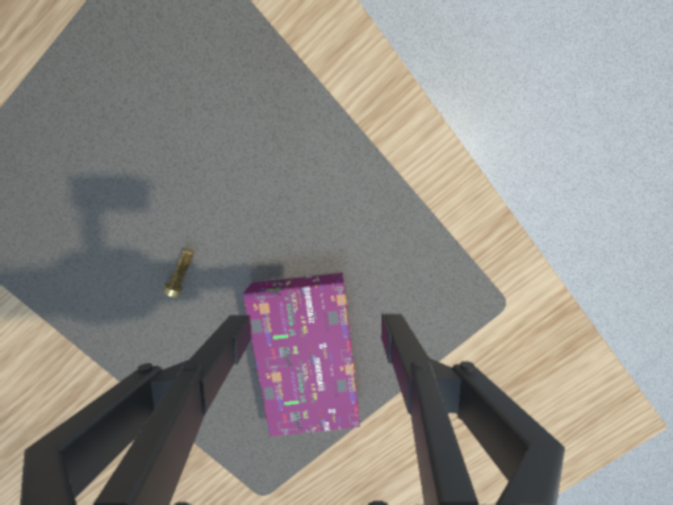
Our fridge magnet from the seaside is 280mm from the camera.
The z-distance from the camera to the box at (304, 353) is 297mm.
